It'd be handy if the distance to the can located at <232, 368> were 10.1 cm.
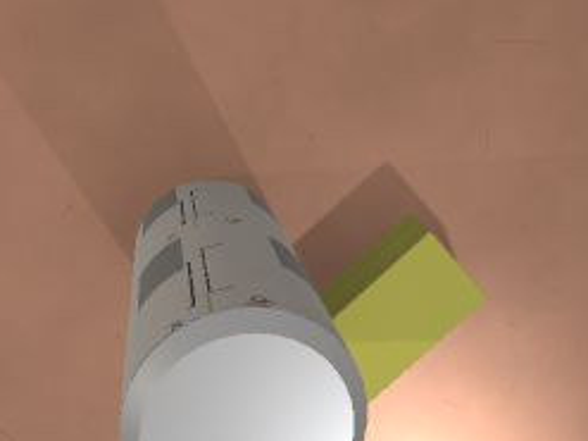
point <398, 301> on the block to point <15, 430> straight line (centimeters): 14.9
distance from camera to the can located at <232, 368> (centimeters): 16.8
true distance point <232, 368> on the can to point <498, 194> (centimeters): 17.6
